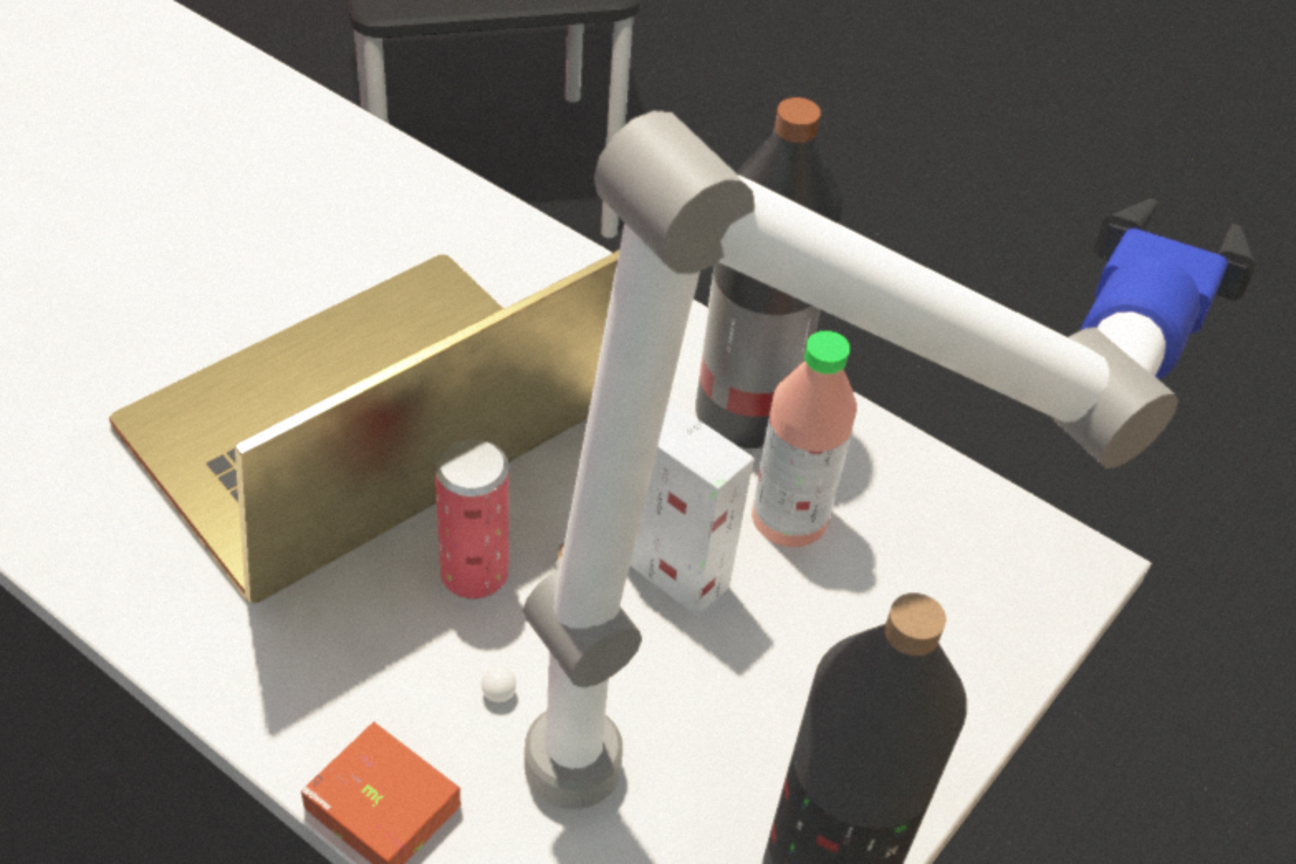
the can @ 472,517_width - 2 in.
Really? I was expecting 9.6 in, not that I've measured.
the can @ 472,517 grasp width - 2 in.
